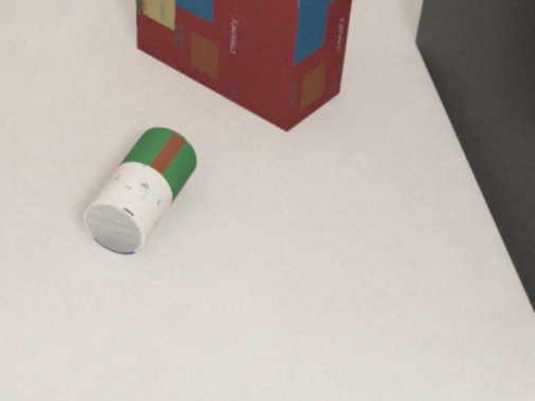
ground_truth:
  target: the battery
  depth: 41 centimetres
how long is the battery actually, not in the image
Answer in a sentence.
It's 5.5 centimetres long.
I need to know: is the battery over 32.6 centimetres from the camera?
Yep
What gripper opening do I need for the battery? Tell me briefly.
2.5 centimetres wide.
